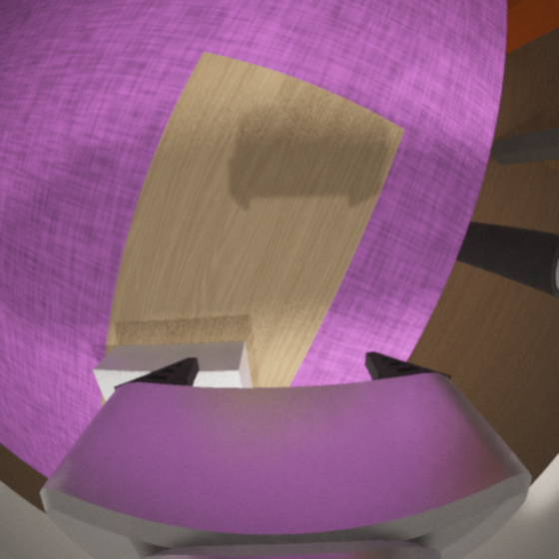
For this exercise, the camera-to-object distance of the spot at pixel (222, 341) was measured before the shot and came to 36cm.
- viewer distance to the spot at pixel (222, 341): 36cm
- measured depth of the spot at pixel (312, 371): 37.6cm
